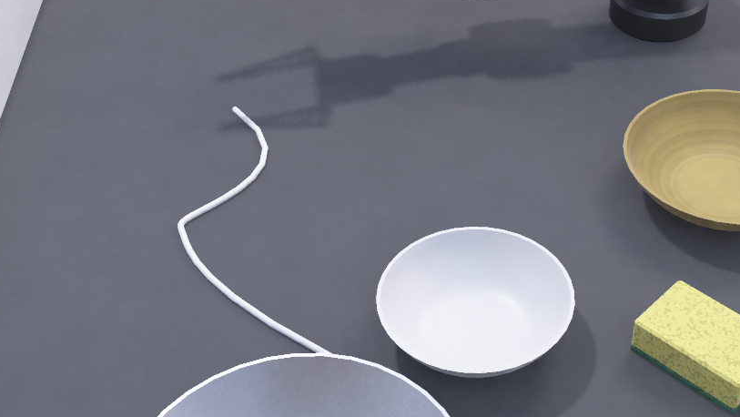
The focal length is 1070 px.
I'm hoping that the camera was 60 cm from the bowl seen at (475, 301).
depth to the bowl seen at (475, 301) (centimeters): 86
